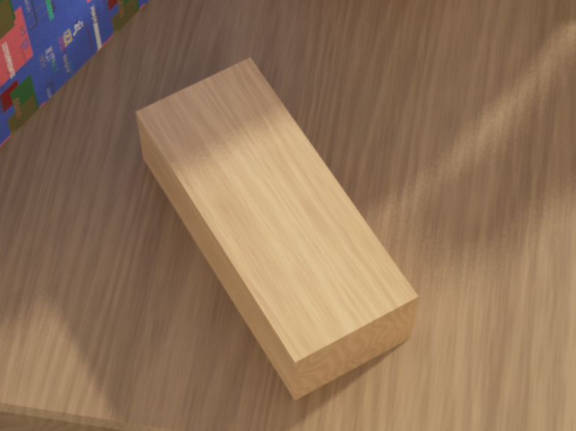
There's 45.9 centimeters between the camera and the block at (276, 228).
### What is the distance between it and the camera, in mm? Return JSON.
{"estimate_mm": 459}

